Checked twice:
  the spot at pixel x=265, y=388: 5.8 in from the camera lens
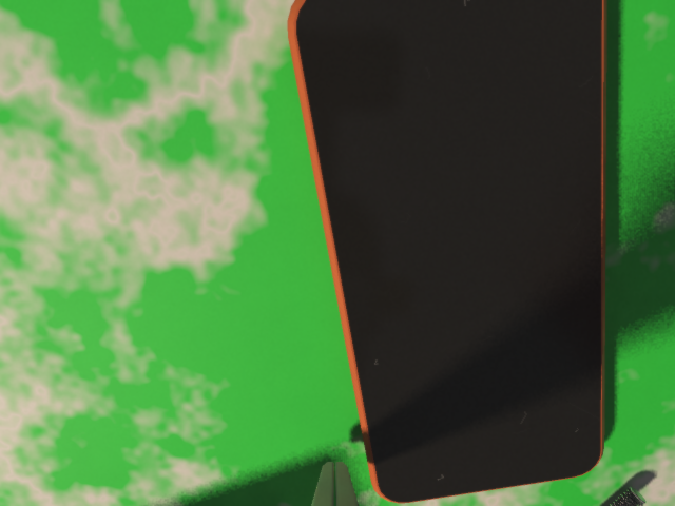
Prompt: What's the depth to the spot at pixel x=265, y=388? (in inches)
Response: 5.8

